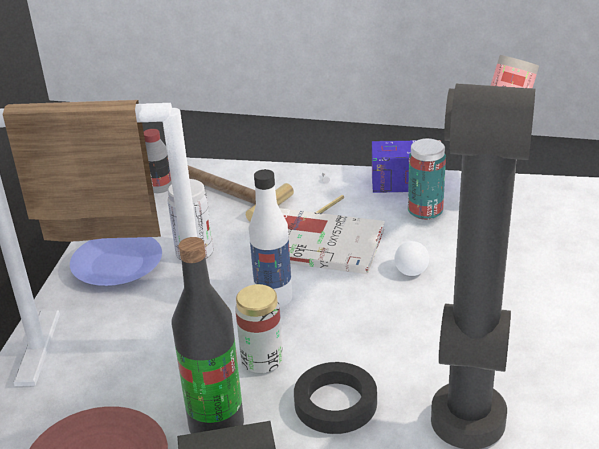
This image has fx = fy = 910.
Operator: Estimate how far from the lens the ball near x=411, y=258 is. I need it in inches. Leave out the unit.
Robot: 58
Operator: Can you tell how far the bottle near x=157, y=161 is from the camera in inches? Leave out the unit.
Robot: 67.8
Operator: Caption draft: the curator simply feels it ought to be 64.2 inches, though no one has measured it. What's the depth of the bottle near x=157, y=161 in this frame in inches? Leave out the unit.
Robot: 67.8
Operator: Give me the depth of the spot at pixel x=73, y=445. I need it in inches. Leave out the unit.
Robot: 48.5
